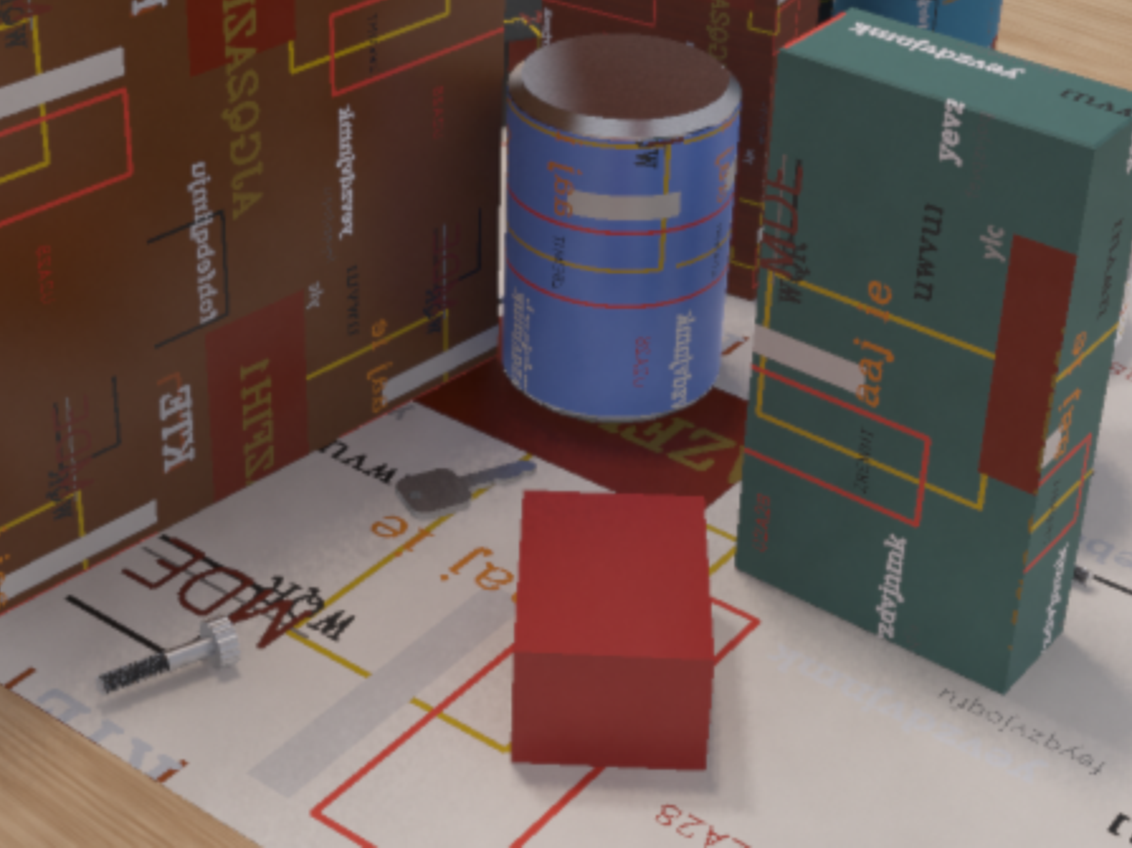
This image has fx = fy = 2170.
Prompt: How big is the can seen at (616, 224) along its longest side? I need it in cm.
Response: 12.6

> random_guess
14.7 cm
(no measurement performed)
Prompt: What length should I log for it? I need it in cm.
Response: 12.6

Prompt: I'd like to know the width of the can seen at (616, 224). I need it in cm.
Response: 7.2

